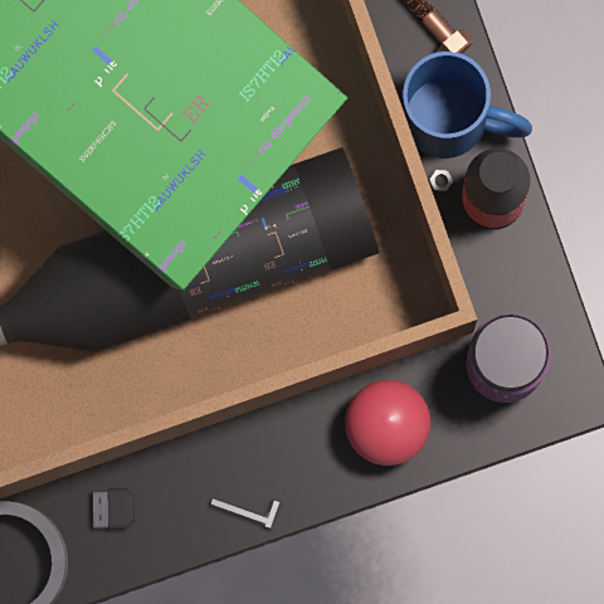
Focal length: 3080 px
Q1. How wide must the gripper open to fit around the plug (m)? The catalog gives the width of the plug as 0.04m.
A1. 0.04m

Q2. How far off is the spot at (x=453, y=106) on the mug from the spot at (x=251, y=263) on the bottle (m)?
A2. 0.28m

